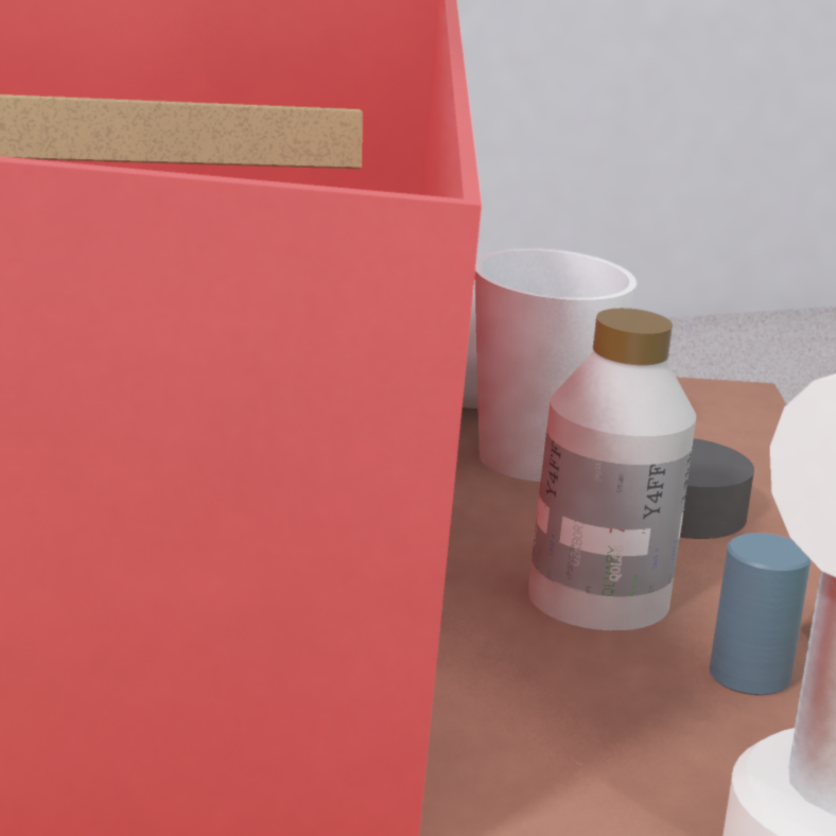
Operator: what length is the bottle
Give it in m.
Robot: 0.127
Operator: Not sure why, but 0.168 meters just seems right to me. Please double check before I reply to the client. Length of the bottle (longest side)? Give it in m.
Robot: 0.127
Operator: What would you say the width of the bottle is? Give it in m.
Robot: 0.057
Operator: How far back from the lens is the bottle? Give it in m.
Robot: 0.841
